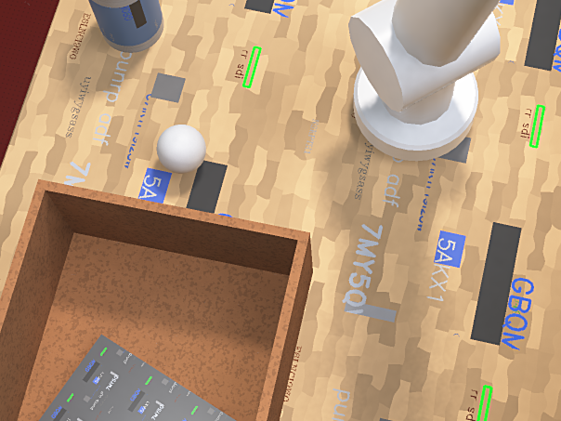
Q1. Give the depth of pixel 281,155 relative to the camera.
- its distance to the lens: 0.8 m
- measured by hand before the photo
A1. 0.8 m

